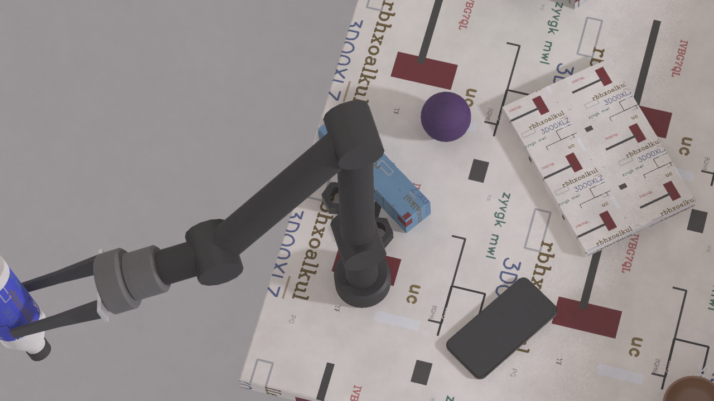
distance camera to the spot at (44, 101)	4.4 m.
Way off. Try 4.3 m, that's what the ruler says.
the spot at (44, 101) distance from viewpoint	4.3 m.
